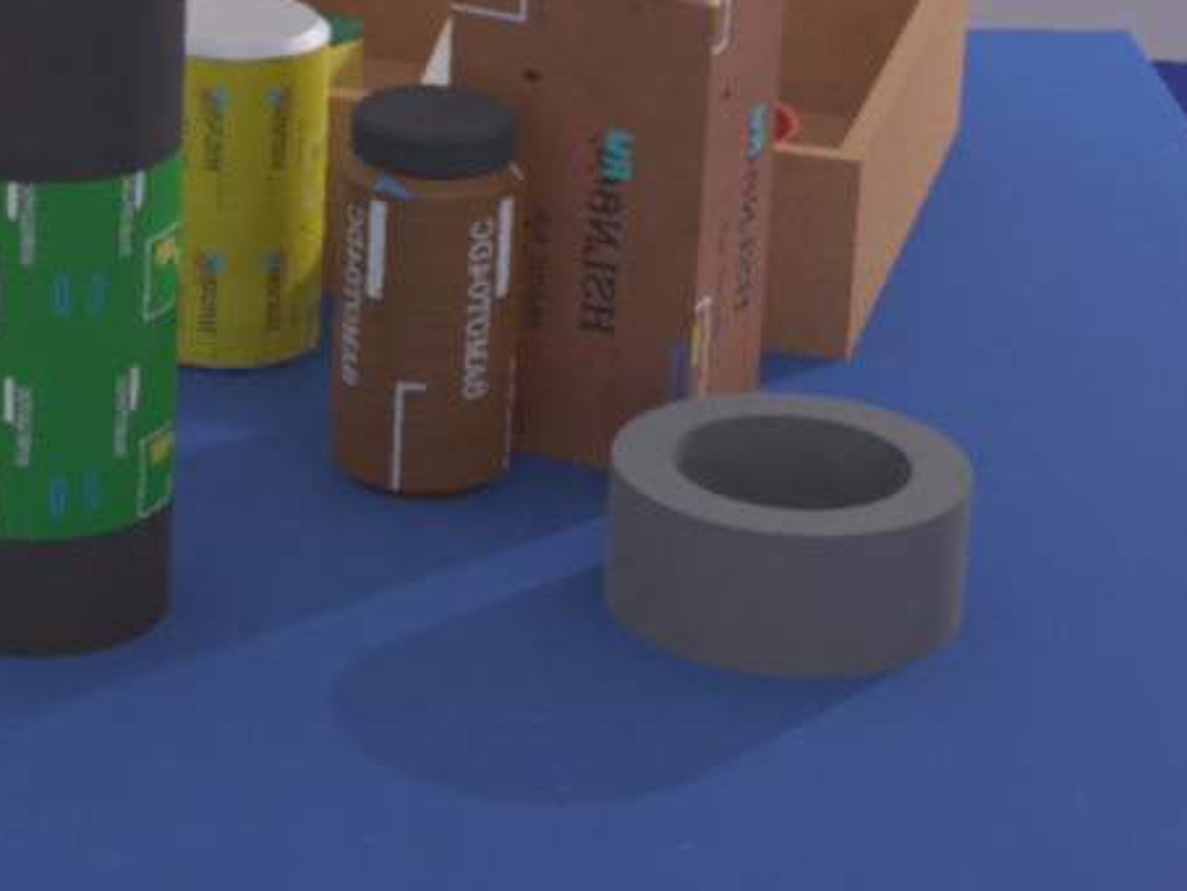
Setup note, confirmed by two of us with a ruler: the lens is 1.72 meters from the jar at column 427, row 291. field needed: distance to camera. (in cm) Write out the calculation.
Depth: about 172.0 cm (from the question)
So the depth is 172.0 cm.
